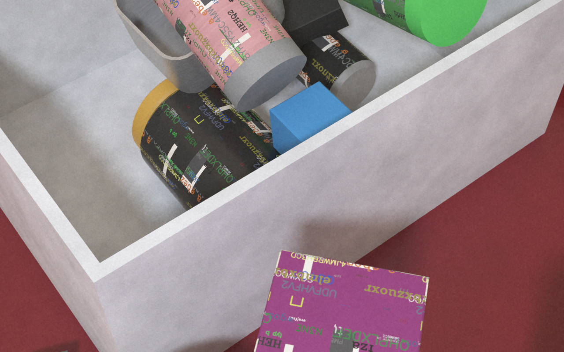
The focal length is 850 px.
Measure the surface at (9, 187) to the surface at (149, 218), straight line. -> 14 cm
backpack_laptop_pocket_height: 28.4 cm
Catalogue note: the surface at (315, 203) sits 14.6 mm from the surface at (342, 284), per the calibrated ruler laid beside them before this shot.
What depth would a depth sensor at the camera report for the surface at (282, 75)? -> 55.9 cm
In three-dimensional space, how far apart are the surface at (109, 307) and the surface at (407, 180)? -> 24 cm
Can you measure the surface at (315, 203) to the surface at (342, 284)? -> It looks closer to 14.6 cm, so I'd double-check that 14.6 mm.
